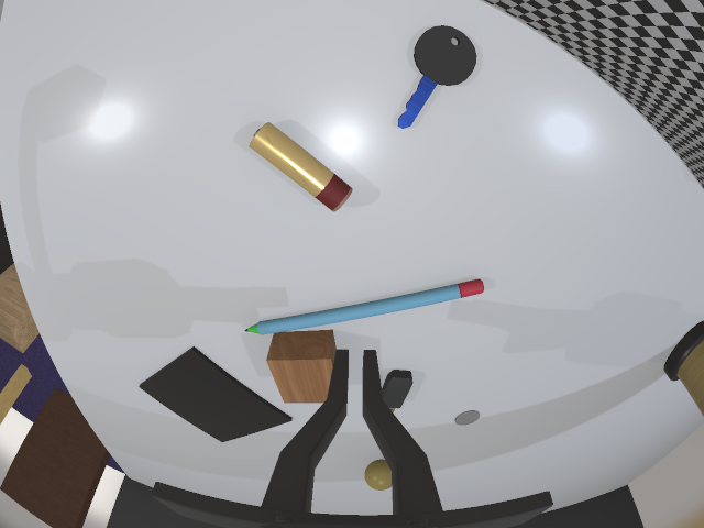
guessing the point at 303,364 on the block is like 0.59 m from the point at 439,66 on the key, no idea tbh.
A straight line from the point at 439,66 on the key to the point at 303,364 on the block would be 0.172 m long.
